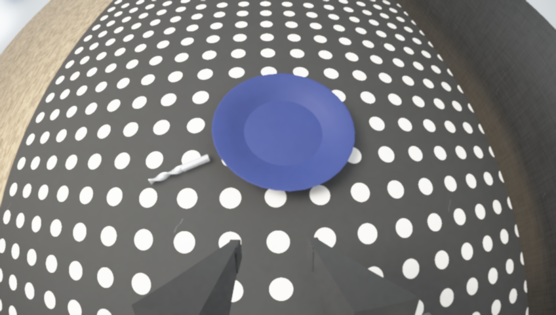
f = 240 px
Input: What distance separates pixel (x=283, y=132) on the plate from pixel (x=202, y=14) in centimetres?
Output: 39.6 cm.
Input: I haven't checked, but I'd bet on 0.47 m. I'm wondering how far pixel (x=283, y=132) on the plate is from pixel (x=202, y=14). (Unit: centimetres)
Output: 39.6 cm.
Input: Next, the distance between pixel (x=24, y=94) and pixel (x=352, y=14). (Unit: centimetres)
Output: 271.4 cm.
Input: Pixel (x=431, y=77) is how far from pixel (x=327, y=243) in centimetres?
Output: 42.5 cm.
